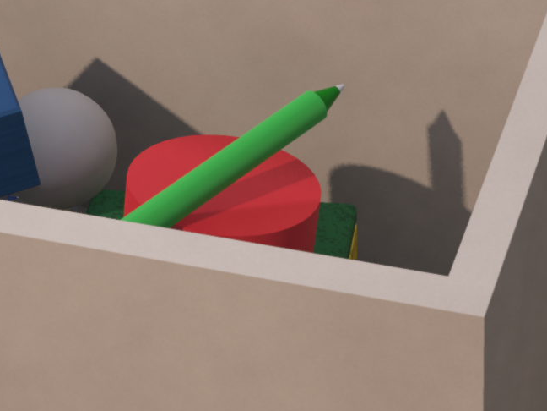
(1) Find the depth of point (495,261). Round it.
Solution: 45 centimetres
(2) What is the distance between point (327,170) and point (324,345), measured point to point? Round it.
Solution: 23 centimetres
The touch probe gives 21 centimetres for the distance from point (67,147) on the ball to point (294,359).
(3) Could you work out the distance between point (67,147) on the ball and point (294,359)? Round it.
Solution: 21 centimetres
